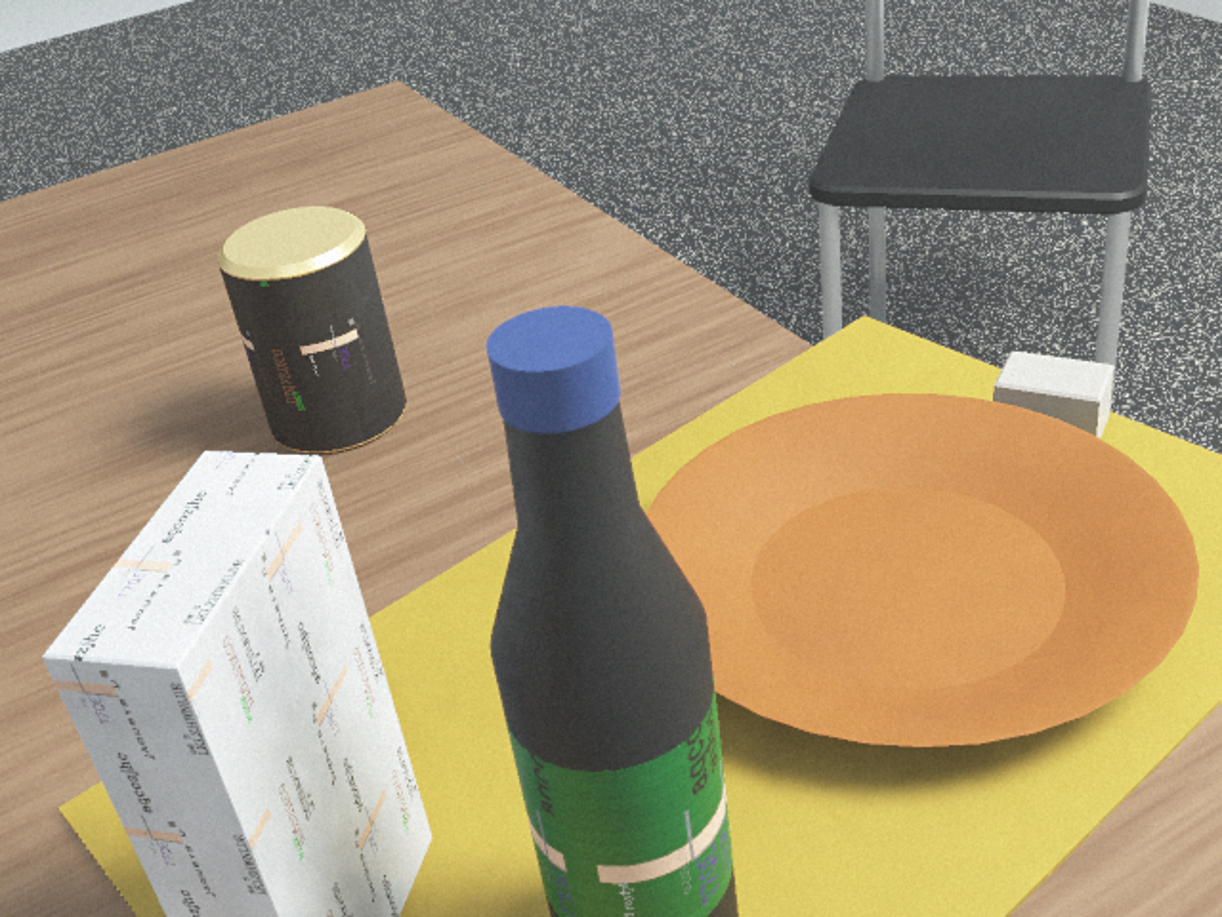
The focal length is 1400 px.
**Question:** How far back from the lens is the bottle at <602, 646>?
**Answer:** 0.353 m

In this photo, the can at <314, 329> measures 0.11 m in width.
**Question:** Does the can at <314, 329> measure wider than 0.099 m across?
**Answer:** yes

